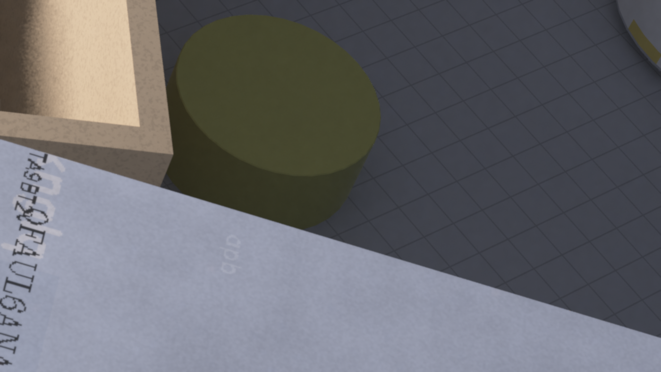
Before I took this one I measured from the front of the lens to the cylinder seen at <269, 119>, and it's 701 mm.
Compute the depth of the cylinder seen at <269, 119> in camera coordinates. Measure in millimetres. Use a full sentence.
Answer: The distance between the lens and the cylinder seen at <269, 119> is 701 mm.
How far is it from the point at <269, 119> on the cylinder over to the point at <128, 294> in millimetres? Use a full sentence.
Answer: The point at <269, 119> on the cylinder and the point at <128, 294> are 232 mm apart.
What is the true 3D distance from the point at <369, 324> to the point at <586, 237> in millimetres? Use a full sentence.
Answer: The segment joining the point at <369, 324> and the point at <586, 237> has a length of 268 mm.
